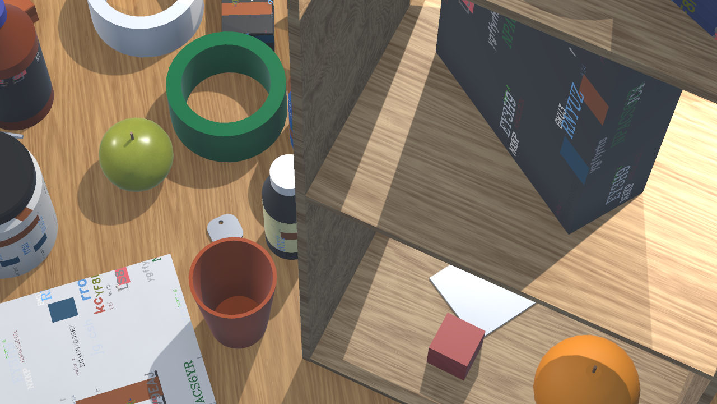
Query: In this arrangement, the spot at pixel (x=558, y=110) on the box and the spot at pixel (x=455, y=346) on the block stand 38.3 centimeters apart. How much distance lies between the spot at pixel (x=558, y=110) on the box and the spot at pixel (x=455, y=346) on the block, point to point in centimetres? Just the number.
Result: 38.3
